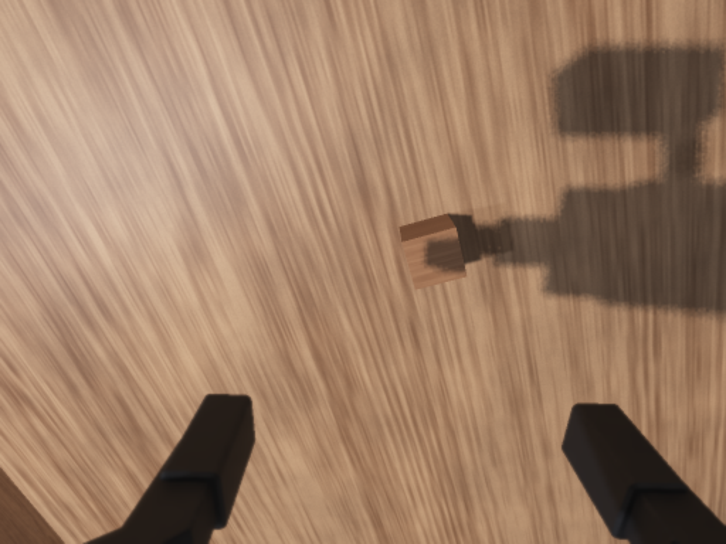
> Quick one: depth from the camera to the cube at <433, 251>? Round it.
18 cm
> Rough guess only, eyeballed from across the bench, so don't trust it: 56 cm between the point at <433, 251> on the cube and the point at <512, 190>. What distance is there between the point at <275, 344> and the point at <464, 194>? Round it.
13 cm
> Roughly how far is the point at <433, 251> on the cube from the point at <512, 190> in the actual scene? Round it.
5 cm
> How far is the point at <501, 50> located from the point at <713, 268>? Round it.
15 cm
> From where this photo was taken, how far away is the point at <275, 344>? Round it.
23 cm
